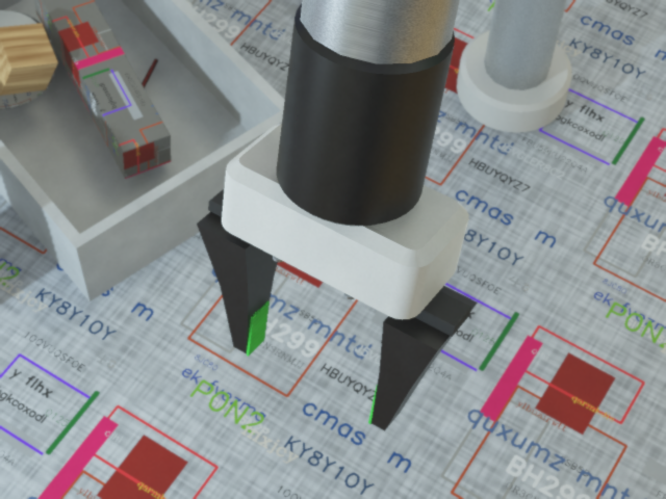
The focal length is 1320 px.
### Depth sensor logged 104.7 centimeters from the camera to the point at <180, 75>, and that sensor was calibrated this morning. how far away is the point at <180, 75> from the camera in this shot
I'll go with the given 104.7 centimeters.

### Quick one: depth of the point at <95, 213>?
That's 97.4 centimeters.

